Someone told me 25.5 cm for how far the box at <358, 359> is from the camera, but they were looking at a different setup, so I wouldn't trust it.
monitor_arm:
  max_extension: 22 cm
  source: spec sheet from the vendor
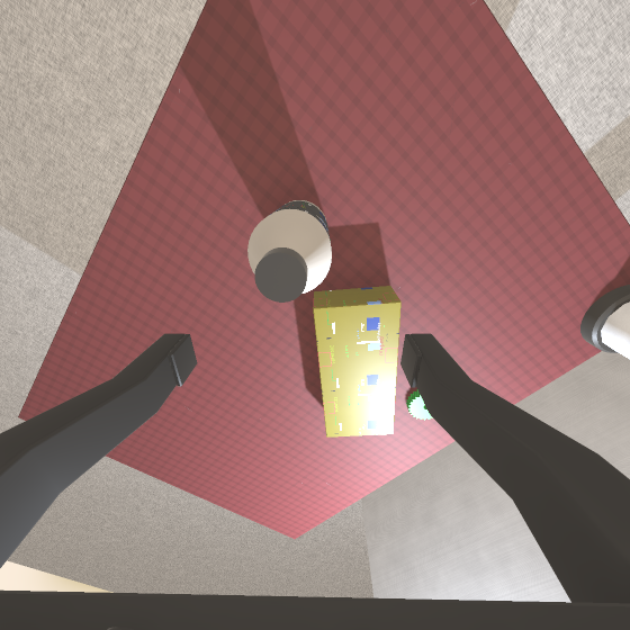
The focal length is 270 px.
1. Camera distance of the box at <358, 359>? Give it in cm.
approx. 32 centimeters
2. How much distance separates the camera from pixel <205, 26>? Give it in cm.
approx. 22.7 centimeters
